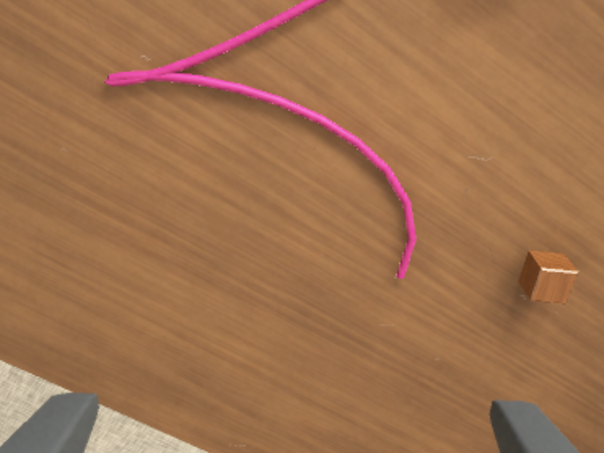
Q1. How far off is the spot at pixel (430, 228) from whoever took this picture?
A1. Roughly 15.4 inches

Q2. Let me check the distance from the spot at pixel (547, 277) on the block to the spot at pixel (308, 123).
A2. Roughly 7.4 inches

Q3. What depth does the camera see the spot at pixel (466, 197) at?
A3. Roughly 15 inches

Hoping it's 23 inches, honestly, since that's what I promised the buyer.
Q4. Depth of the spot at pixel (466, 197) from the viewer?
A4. Roughly 15 inches

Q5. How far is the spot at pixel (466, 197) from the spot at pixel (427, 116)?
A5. Roughly 2.5 inches

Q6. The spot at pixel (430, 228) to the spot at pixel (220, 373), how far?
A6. Roughly 7.7 inches

